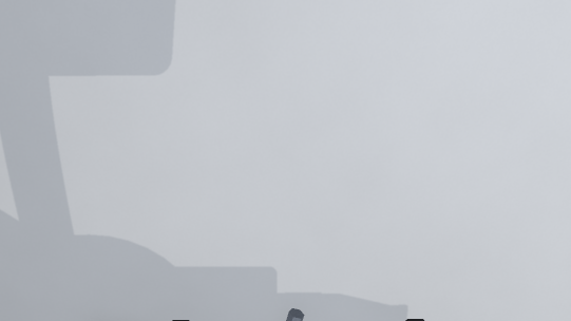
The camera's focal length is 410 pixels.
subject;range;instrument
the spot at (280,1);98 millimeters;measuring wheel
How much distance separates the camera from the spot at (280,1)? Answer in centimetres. 9.8 centimetres.
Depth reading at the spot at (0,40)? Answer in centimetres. Roughly 9.8 centimetres.
